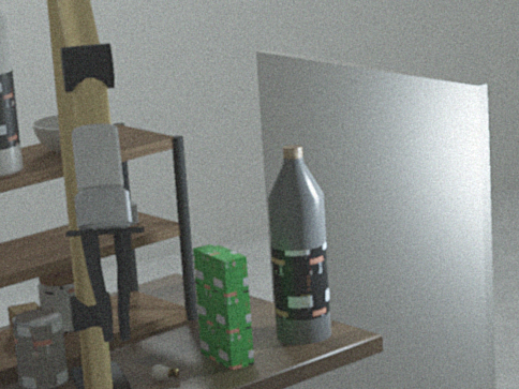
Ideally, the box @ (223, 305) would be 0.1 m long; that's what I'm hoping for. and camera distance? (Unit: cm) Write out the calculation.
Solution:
True span ≈ 18.8 cm
Opposite edges: (219, 246), (228, 368)
Apparent span = sqrt((228 - 219)^2 + (368 - 246)^2) = 122 px
Focal length ≈ 1910 px
Depth = focal length * true span / apparent span = 1910 * 18.8 / 122 = 294.3 cm
